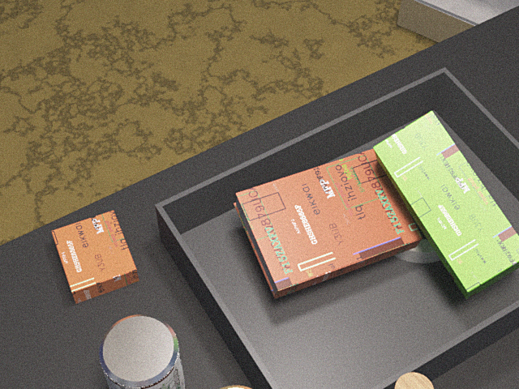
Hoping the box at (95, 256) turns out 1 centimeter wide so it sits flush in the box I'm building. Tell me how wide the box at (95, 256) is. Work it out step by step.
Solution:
Distance from the camera ≈ 95.0 cm
Opposite edges: (63, 267), (126, 246)
Apparent span = √((126 - 63)² + (267 - 246)²) = 66 px
Focal length ≈ 860 px
True span = distance from the camera × apparent span / focal length = 95.0 × 66 / 860 = 7.3 cm
